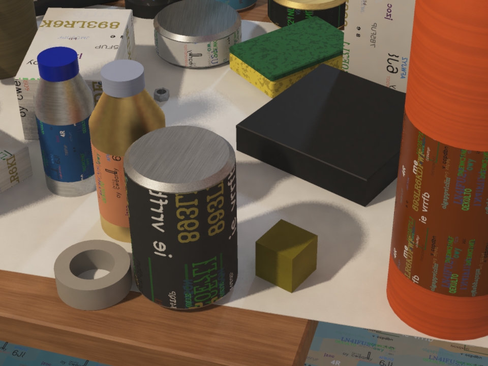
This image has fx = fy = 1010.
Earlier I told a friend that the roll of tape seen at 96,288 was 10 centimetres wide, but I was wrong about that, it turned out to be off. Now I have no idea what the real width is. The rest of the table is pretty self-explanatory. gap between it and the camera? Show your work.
Physical span: about 5.2 cm
Opposite edges: (56, 280), (131, 268)
Span in the image = sqrt((131 - 56)^2 + (280 - 268)^2) = 76 px
Depth = focal length * physical span / span in the image = 1010 * 5.2 / 76 = 69.1 cm
